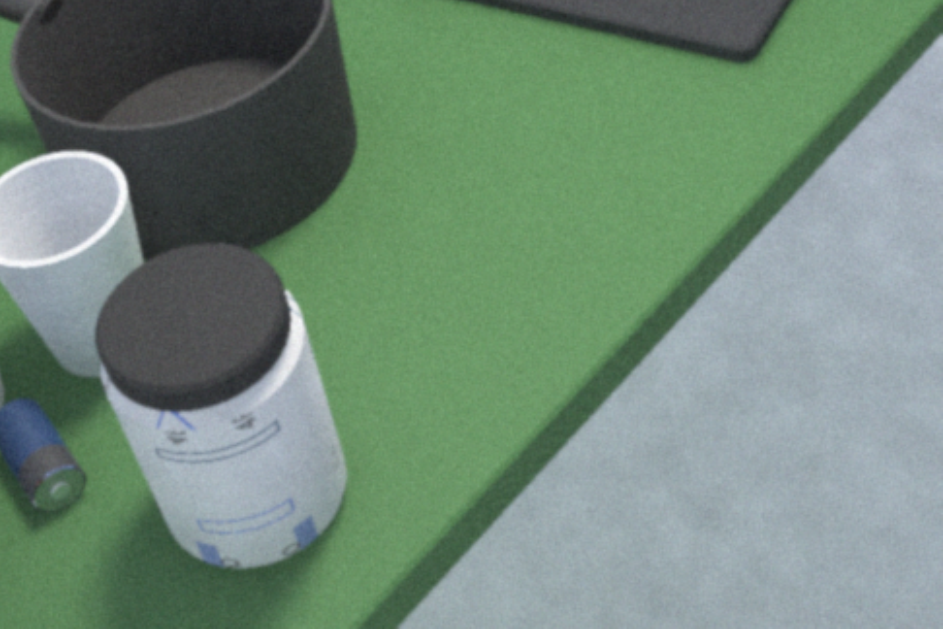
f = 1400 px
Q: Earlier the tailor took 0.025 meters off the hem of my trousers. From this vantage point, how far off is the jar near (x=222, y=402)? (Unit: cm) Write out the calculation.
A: Real size: about 7.8 cm
Opposite edges: (132, 448), (315, 363)
Size in pixels = sqrt((315 - 132)^2 + (448 - 363)^2) = 202 px
Depth = focal length * real size / size in pixels = 1400 * 7.8 / 202 = 54.1 cm
